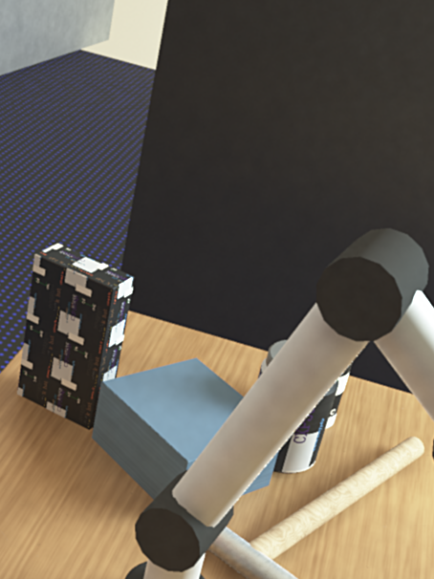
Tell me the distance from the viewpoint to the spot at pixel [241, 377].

1.249 m

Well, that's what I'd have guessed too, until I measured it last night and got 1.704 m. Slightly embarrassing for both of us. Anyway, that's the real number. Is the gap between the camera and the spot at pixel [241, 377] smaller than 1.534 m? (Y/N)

N

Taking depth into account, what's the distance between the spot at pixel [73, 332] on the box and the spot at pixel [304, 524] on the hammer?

0.411 m

